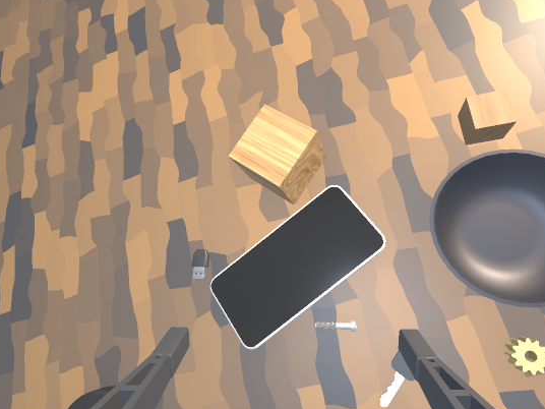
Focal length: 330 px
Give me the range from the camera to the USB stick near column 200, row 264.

About 33.4 cm

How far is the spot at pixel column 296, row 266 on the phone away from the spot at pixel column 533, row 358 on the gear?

About 19.2 cm

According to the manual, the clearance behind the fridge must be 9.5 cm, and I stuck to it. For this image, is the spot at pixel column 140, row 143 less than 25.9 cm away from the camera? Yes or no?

No

